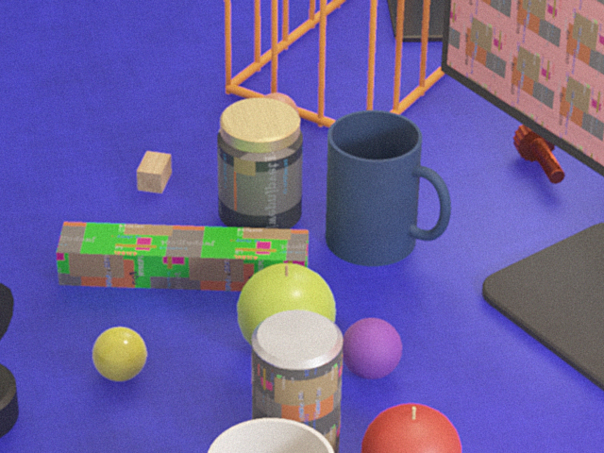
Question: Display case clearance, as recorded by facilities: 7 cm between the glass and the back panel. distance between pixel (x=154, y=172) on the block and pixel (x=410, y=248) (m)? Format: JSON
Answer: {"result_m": 0.25}

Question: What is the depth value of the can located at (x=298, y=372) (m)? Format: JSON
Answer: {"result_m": 1.34}

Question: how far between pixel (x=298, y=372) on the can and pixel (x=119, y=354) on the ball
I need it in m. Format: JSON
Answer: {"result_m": 0.2}

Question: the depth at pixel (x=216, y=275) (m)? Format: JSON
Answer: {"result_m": 1.59}

